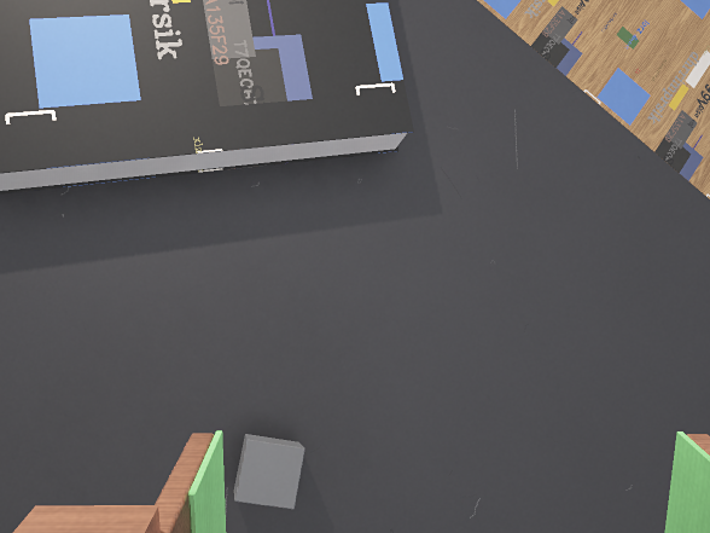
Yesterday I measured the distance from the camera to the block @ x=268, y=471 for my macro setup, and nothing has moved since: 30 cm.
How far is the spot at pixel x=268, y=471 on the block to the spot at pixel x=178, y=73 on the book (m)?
0.208 meters

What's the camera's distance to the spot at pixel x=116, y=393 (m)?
It's 0.319 meters away.

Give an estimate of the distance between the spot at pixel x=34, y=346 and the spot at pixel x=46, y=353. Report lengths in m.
I get 0.007 meters.

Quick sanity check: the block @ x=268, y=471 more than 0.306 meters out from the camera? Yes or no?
no

